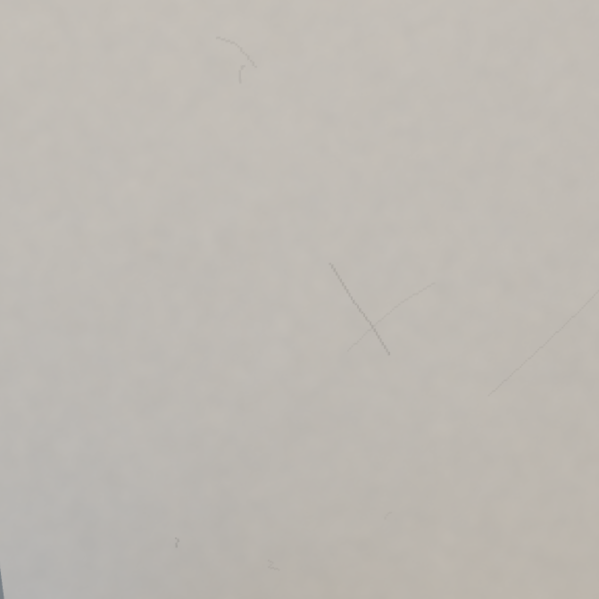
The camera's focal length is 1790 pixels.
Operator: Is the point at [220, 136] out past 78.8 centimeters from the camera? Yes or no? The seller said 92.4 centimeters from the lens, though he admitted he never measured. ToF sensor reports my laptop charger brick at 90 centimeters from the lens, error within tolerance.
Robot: No
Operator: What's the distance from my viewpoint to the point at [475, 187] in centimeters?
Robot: 28.7 centimeters
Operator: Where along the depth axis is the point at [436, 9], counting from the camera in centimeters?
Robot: 27.1 centimeters
